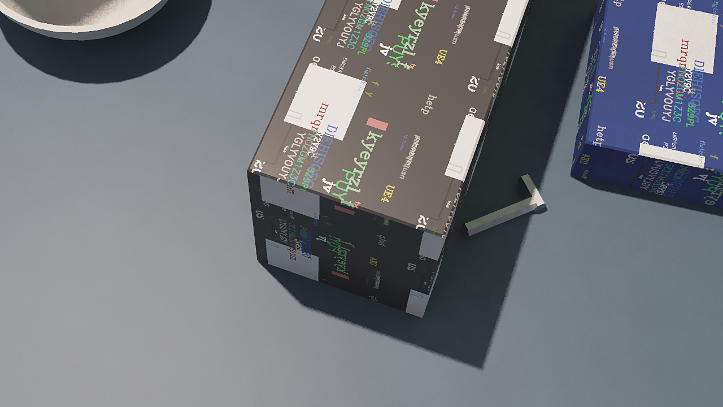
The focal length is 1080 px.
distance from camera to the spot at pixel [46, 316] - 0.414 meters.
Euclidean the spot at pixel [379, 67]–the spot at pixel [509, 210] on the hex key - 0.094 meters.
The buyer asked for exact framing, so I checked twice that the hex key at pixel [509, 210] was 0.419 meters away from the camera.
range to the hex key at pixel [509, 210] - 0.419 meters.
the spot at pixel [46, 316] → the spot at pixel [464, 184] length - 0.163 meters.
